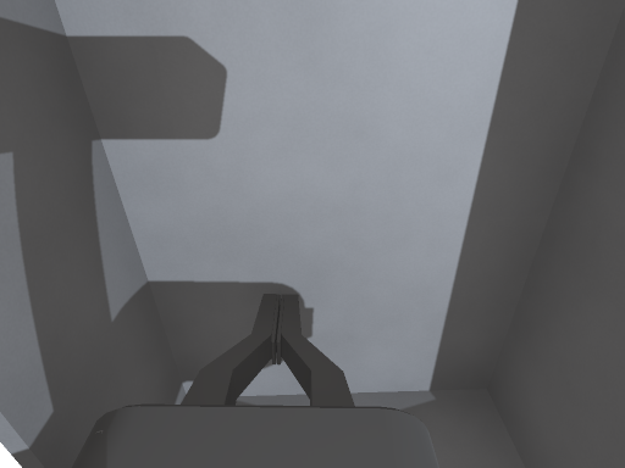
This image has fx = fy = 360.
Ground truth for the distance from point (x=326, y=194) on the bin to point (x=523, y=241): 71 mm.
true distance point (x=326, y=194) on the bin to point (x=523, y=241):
71 mm
